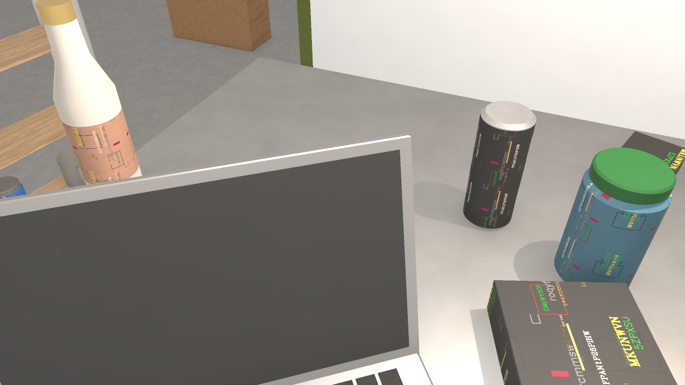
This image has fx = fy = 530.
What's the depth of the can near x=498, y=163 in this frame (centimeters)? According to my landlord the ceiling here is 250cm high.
52cm
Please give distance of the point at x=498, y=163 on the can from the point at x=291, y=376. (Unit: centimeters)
28cm
